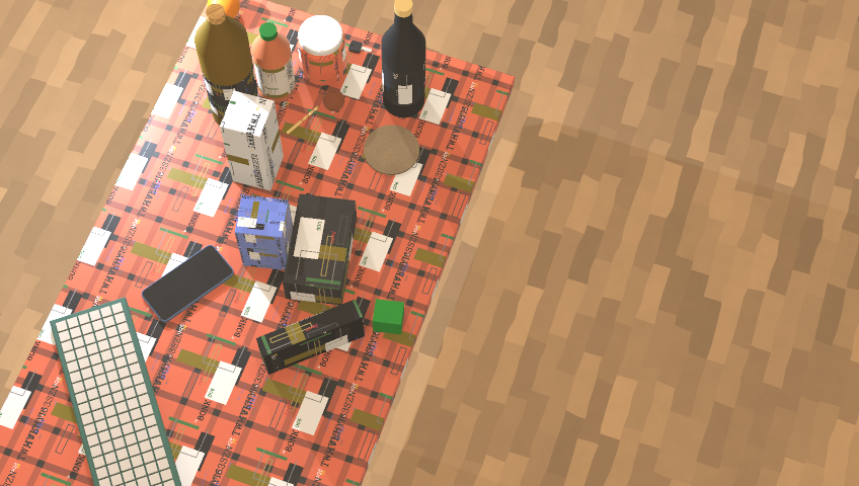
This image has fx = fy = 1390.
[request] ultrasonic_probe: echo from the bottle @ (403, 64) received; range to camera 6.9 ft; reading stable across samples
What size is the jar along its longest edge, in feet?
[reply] approx. 0.4 ft
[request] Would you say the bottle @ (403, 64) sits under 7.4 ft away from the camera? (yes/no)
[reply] yes
